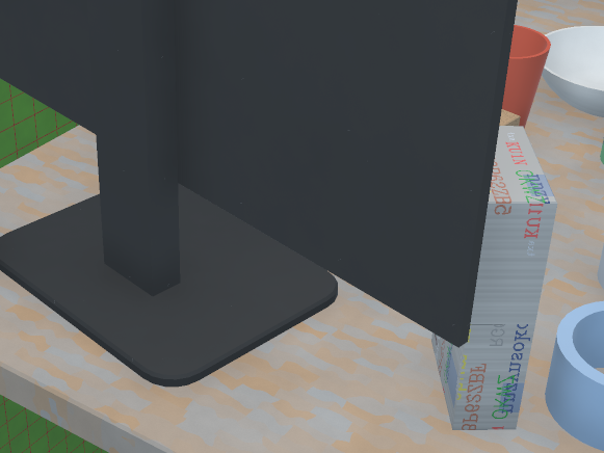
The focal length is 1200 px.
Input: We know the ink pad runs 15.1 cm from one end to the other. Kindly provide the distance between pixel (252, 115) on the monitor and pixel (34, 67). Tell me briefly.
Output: roughly 23.9 cm
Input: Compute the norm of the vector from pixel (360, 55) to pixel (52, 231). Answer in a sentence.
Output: It comes to 35 cm.
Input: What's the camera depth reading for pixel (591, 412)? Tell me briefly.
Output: About 72.3 cm from the camera.
